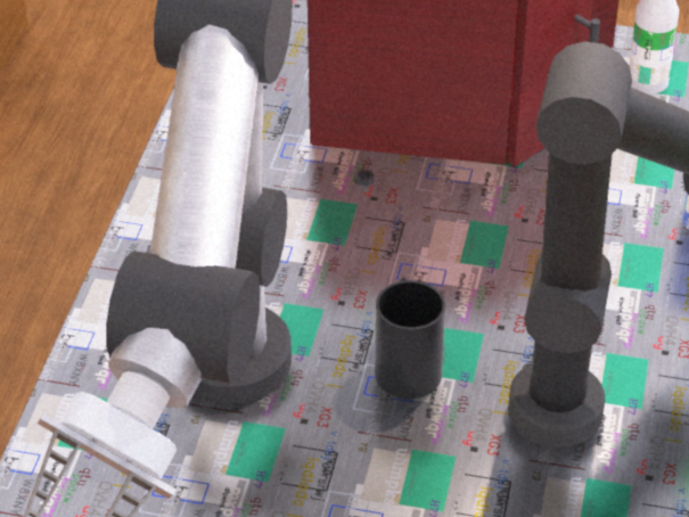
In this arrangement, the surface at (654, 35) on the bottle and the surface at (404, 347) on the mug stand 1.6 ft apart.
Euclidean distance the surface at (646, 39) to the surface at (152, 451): 2.7 ft
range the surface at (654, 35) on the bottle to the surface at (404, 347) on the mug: 1.6 ft
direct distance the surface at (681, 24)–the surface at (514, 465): 4.6 ft
